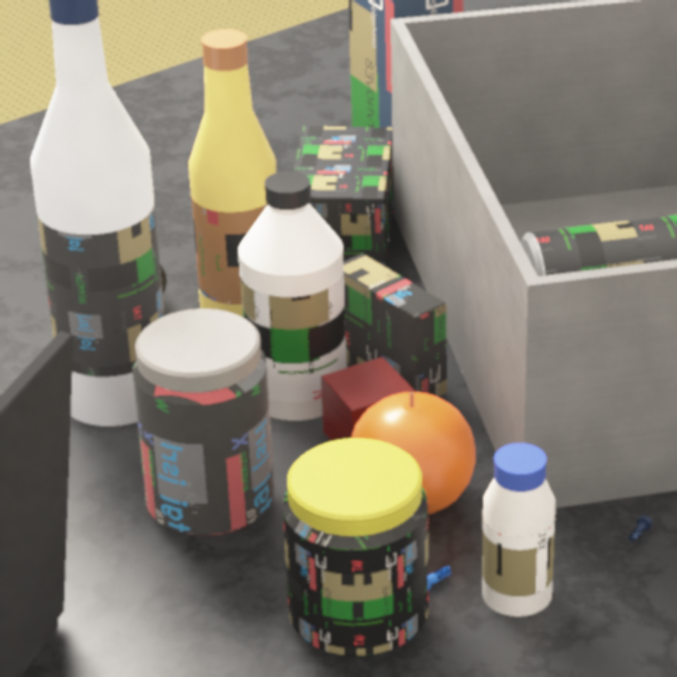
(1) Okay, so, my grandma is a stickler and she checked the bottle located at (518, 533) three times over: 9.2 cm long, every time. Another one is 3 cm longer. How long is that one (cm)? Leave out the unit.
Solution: 12.2
